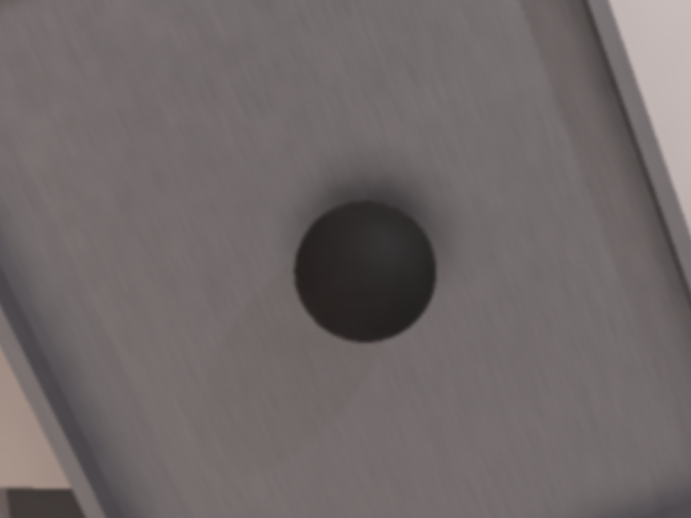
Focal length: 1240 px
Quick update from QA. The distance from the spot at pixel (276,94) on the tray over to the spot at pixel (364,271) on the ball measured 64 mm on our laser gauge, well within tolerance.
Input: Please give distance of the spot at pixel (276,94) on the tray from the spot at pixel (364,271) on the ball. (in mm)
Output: It comes to 64 mm.
